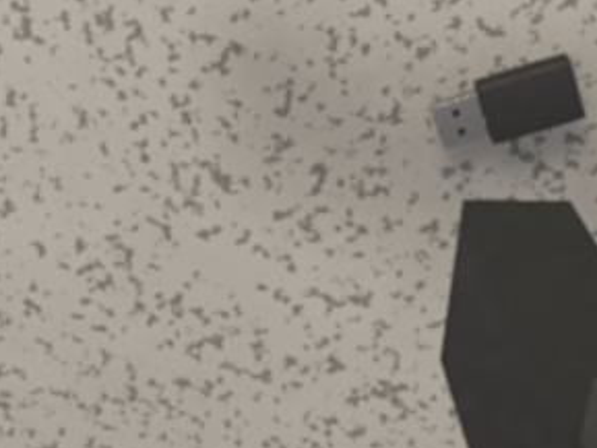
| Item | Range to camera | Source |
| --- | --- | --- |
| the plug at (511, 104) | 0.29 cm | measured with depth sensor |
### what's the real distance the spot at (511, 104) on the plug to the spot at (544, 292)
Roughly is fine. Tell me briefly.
approx 0.19 m

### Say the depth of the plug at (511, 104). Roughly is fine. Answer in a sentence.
Roughly 0.29 m. The 0.29 cm figure must have the wrong number or unit.

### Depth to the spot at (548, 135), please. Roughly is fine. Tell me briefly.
Roughly 0.3 m.

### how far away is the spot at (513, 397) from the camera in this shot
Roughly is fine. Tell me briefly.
It's 0.1 m away.

